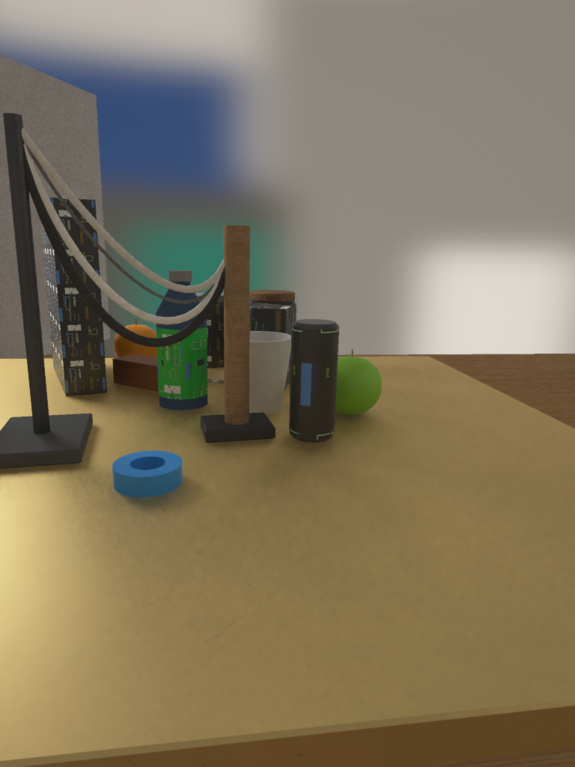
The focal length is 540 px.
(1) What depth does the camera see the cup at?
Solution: around 0.686 m
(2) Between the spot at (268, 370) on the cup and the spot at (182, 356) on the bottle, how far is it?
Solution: around 0.115 m
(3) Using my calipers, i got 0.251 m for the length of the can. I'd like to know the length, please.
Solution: 0.251 m
